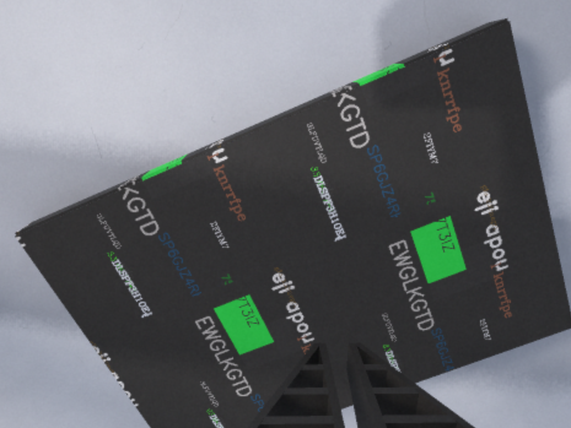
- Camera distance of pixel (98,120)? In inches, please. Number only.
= 5.9
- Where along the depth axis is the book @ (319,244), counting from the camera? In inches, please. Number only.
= 6.1
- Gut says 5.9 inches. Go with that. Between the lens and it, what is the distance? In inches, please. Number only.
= 6.1
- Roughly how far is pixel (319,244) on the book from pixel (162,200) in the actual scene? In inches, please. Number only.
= 2.3
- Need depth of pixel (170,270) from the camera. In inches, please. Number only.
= 6.2
